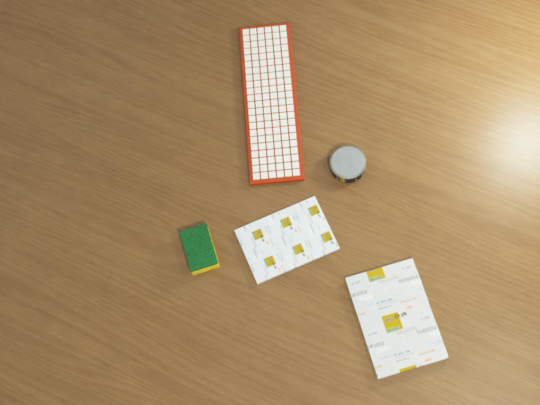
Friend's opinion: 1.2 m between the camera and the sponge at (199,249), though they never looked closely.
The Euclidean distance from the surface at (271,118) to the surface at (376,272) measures 0.5 m.
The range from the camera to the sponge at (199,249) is 1.8 m.
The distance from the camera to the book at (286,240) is 1.8 m.
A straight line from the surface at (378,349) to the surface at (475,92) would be 0.7 m long.
